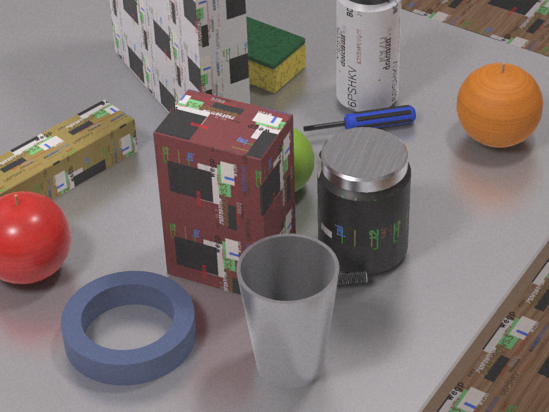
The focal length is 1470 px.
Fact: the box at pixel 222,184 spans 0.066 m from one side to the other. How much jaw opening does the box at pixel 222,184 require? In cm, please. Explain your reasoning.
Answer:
True size: about 6.6 cm (from the question)
There's nothing to calculate: the width is 6.6 cm.
